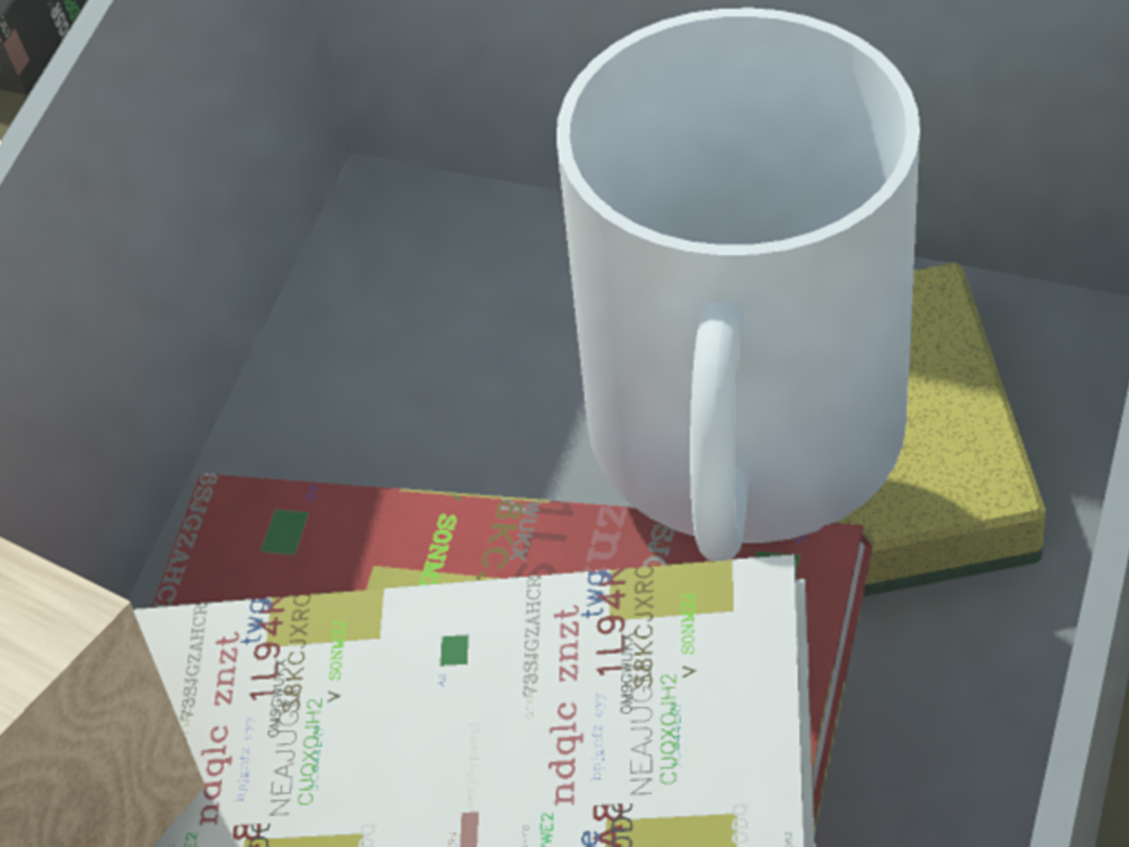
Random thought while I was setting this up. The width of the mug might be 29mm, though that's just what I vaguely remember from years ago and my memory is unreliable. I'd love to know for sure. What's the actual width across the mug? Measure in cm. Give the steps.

Distance ≈ 54.0 cm
Opposite edges: (574, 301), (912, 264)
Span in the image = √((912 - 574)² + (301 - 264)²) = 340 px
Focal length ≈ 2230 px
Actual span = distance · span in the image / focal length = 54.0 · 340 / 2230 = 8.2 cm
